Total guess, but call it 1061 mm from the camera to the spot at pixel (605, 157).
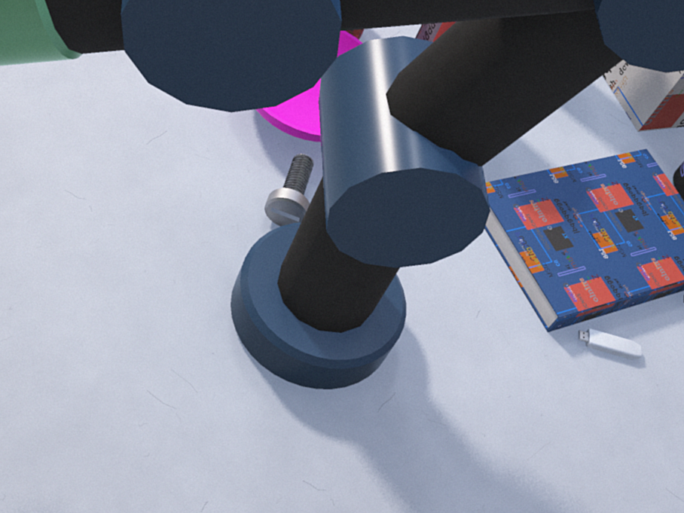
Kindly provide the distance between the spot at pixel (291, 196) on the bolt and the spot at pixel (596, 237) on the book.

Approx. 243 mm

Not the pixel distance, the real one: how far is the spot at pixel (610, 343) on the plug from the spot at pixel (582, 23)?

Approx. 351 mm

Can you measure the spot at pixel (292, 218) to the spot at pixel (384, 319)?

Approx. 104 mm

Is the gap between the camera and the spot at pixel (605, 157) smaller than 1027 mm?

Yes

